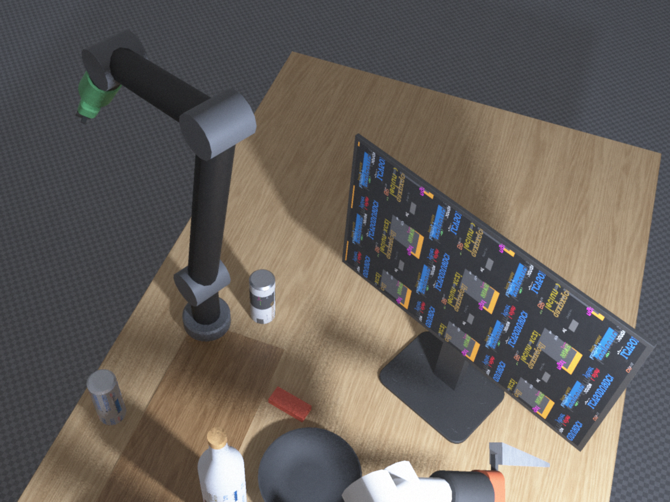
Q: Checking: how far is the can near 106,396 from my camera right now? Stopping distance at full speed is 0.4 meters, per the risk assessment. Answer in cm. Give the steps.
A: Real span ~ 5.1 cm
Opposite edges: (92, 401), (120, 392)
Span in the image = sqrt((120 - 92)**2 + (401 - 392)**2) = 29 px
Focal length ~ 830 px
Distance from the camera = focal length * real span / span in the image = 830 * 5.1 / 29 = 146.0 cm
